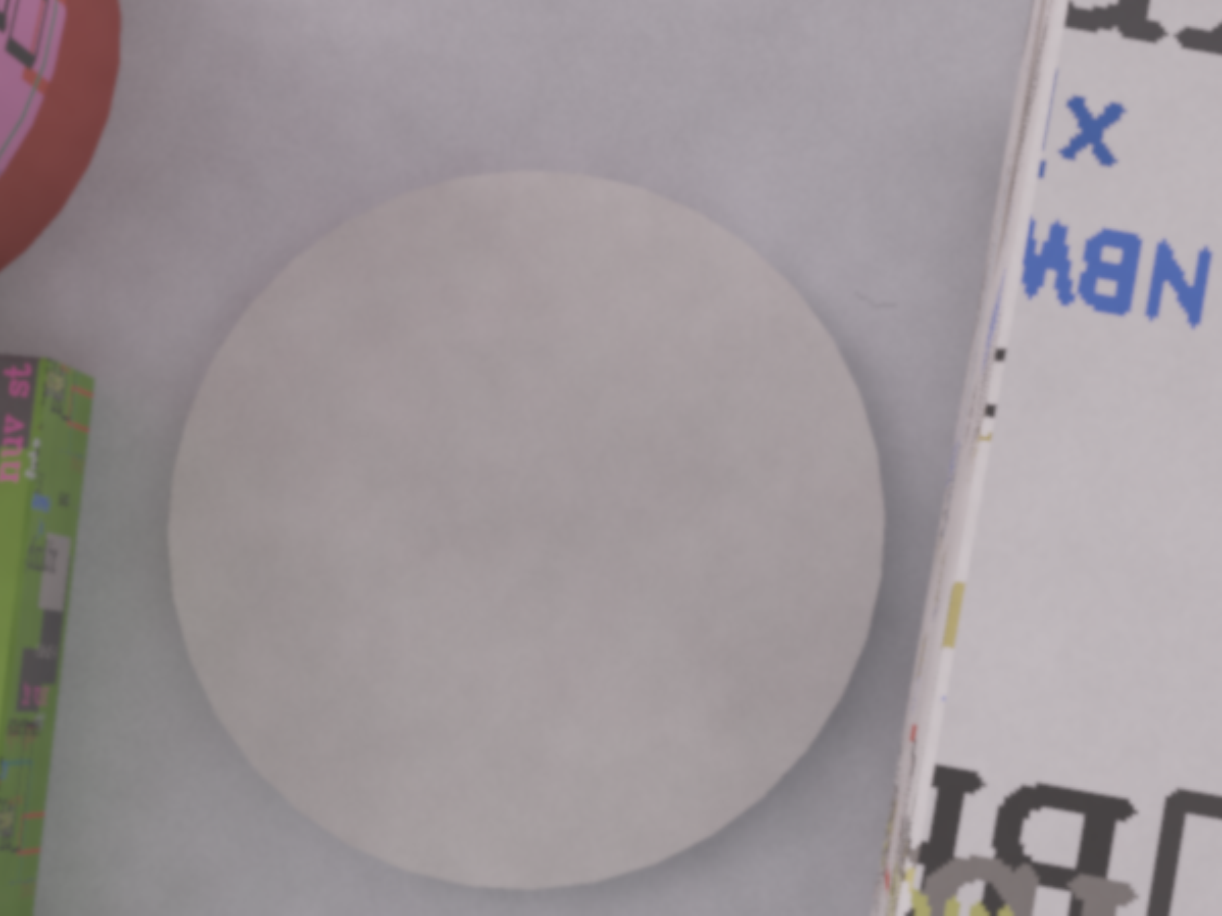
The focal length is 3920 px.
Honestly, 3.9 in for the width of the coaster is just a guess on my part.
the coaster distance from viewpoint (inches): 22.1
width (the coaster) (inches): 4
